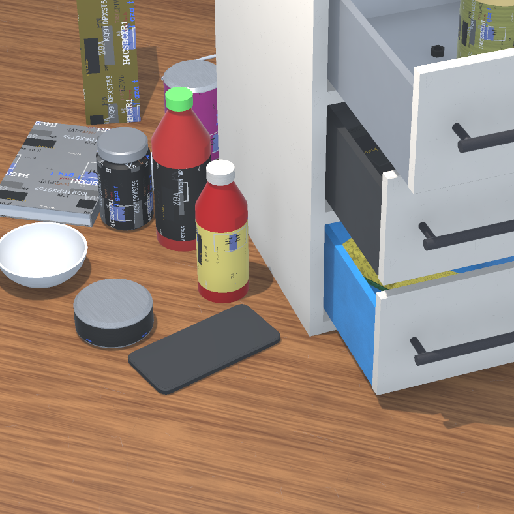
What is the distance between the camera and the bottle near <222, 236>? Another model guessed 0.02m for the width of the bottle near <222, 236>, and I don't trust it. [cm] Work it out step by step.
True size ≈ 5.5 cm
Endpoints: (195, 232), (247, 231)
Size in the image = √((247 - 195)² + (232 - 231)²) = 52 px
Focal length ≈ 1740 px
Depth = focal length × true size / size in the image = 1740 × 5.5 / 52 = 184.0 cm
